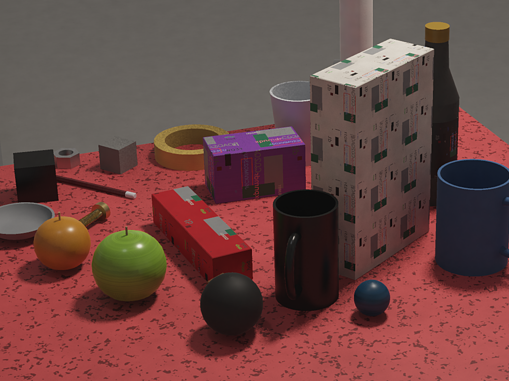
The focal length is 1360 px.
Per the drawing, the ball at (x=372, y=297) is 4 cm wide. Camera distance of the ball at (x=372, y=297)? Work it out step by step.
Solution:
Physical size ≈ 4.0 cm (as stated)
Opposite edges: (359, 285), (384, 310)
Apparent size = √((384 - 359)² + (310 - 285)²) = 35 px
Distance = focal length · physical size / apparent size = 1360 · 4.0 / 35 = 155.4 cm
